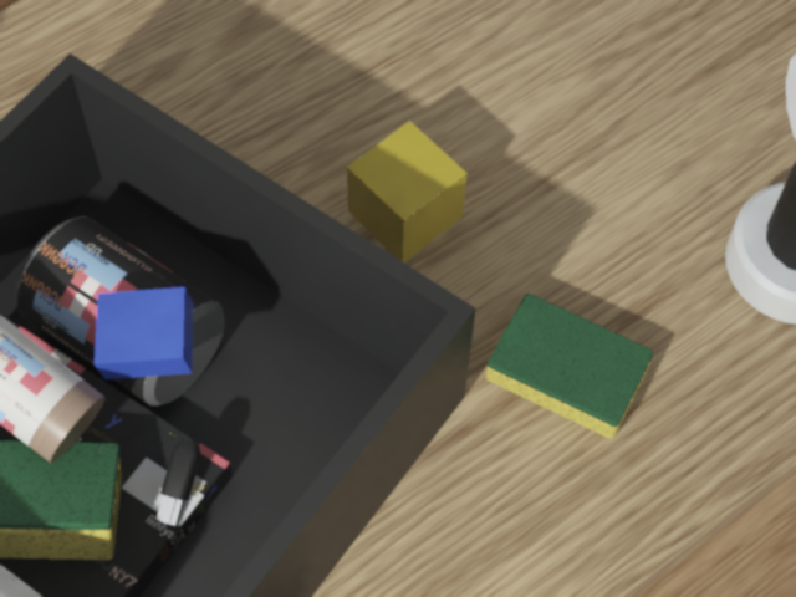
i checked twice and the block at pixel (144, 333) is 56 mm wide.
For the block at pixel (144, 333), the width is 56 mm.
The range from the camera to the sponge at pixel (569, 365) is 962 mm.
